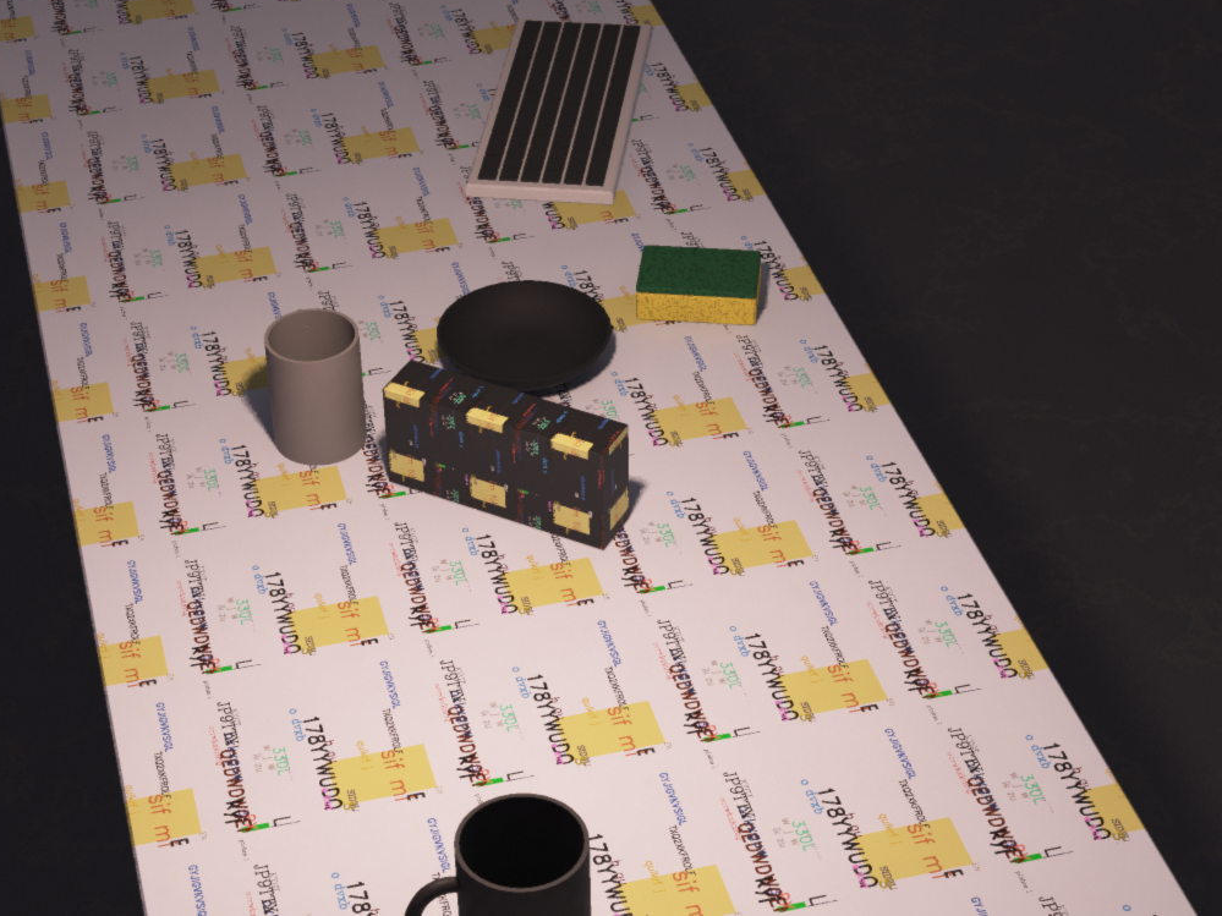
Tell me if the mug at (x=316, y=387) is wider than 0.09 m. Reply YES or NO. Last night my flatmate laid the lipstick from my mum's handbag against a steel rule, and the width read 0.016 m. NO
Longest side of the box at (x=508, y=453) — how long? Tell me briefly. The true length of the box at (x=508, y=453), not its pixel size, is 0.19 m.
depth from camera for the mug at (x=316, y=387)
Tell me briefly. The distance between the lens and the mug at (x=316, y=387) is 2.07 m.
